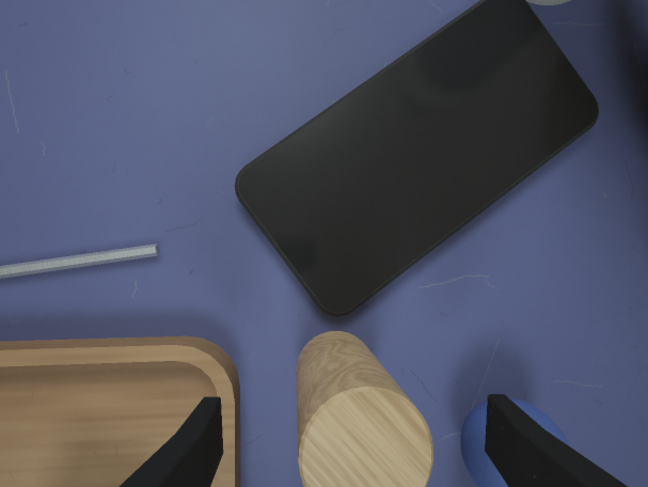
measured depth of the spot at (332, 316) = 6.3 inches
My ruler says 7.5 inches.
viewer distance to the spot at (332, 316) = 7.5 inches
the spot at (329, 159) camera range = 7.2 inches
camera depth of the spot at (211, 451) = 4.6 inches
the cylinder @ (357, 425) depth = 4.2 inches
